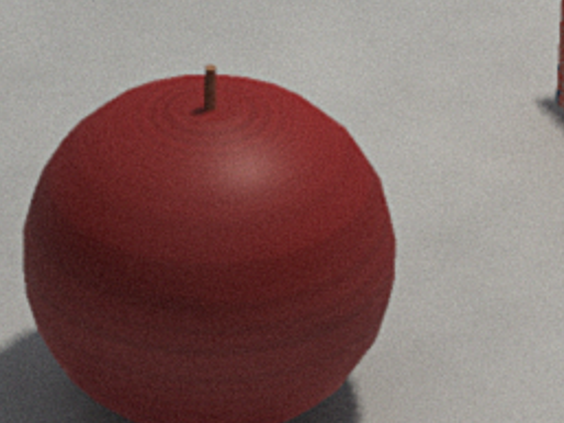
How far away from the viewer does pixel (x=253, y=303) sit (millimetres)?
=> 1058 mm
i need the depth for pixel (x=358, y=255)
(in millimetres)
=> 1071 mm
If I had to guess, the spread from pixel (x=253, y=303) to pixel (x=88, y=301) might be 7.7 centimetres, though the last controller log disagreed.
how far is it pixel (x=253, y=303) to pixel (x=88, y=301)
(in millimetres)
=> 36 mm
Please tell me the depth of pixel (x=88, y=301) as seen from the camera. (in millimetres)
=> 1066 mm
